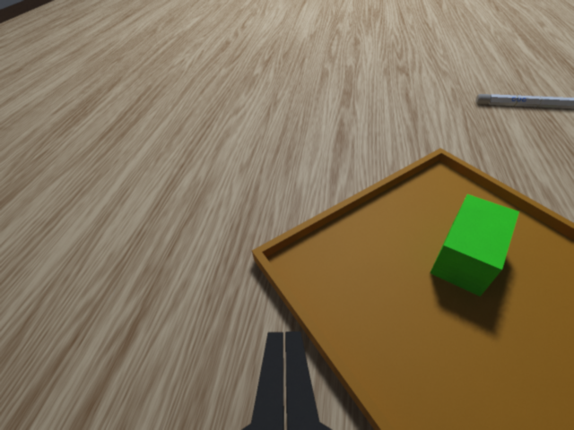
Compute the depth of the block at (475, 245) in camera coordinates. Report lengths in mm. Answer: 153 mm
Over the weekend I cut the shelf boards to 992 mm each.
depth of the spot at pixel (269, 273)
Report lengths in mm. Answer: 171 mm
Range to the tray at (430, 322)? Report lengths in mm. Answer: 155 mm
